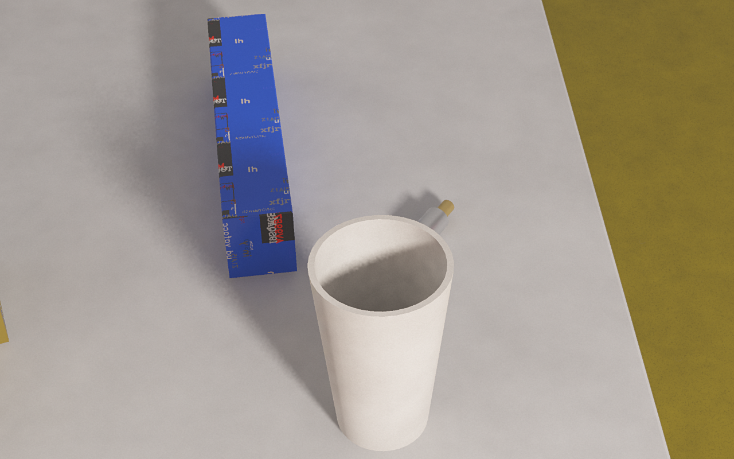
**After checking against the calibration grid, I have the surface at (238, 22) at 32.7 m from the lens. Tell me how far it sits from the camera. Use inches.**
32.7 m can't be right. It looks like about 32.7 inches.

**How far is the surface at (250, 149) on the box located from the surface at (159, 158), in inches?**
3.7 inches

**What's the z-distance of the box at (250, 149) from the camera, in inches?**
28.8 inches

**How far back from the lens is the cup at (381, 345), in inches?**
22.2 inches

